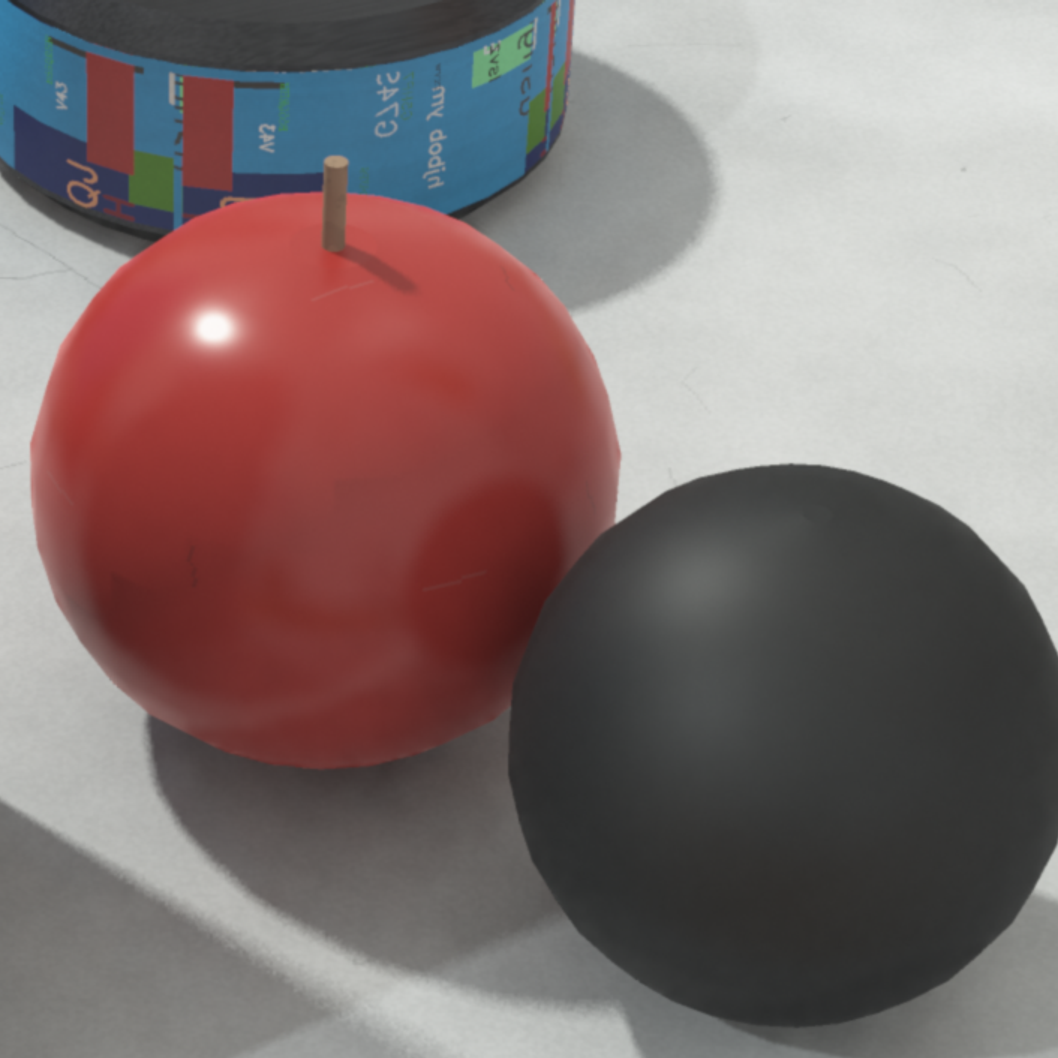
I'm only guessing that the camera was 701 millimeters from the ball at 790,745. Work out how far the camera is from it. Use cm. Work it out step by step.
Real size ≈ 5.5 cm
Edges: (590, 545), (988, 944)
Size in pixels = √((988 - 590)² + (944 - 545)²) = 564 px
Focal length ≈ 3900 px
Distance from the camera = focal length · real size / size in pixels = 3900 · 5.5 / 564 = 38.0 cm
